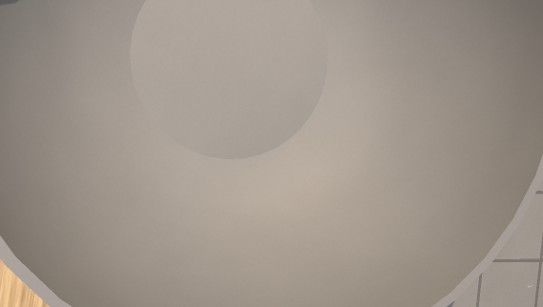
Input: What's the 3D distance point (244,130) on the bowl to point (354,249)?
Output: 5.7 cm
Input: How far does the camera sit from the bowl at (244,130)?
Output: 24.7 cm
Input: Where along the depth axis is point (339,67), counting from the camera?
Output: 25.4 cm
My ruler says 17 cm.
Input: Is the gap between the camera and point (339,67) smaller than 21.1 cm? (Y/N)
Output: Y
